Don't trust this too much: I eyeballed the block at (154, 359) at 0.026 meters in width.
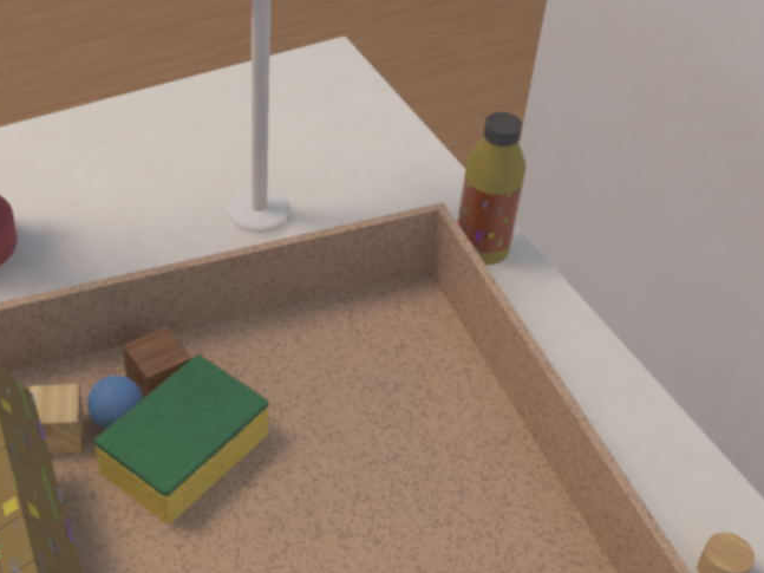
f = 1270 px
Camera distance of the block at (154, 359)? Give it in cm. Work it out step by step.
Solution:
Physical span ≈ 5.0 cm
Endpoints: (126, 377), (176, 338)
Span in pixels = √((176 − 126)² + (377 − 338)²) = 63 px
Distance from the camera = focal length × physical span ÷ span in pixels = 1270 × 5.0 ÷ 63 = 100.8 cm
